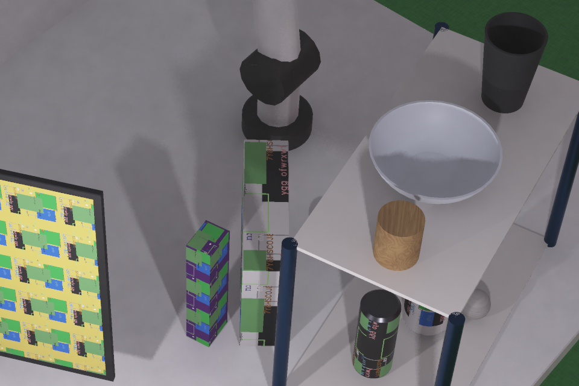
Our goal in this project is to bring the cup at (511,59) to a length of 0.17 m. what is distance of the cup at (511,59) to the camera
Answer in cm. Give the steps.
Real size ≈ 12.7 cm
Endpoints: (512, 112), (517, 12)
Size in pixels = √((517 − 512)² + (112 − 12)²) = 100 px
Focal length ≈ 1570 px
Depth = focal length × real size / size in pixels = 1570 × 12.7 / 100 = 199.4 cm
